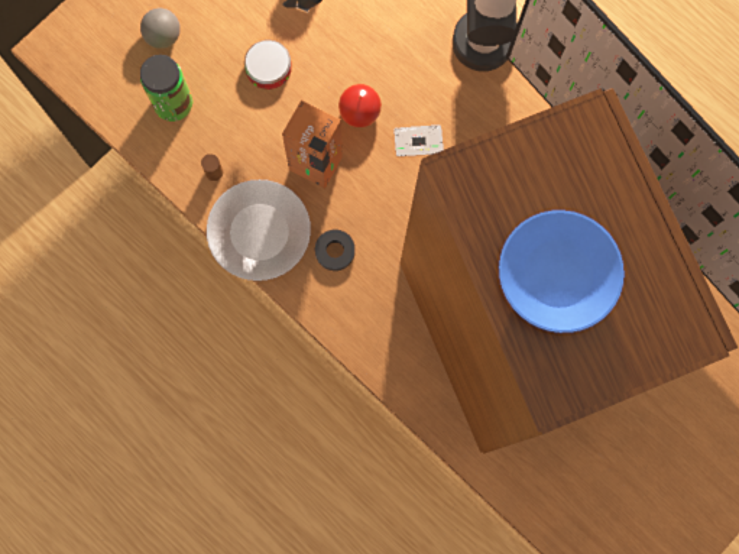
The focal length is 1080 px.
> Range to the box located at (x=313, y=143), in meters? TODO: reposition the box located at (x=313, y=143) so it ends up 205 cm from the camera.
1.75 m
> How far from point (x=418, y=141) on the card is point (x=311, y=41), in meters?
0.28 m
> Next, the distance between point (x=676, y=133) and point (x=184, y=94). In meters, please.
0.84 m
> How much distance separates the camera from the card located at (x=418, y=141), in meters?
1.96 m
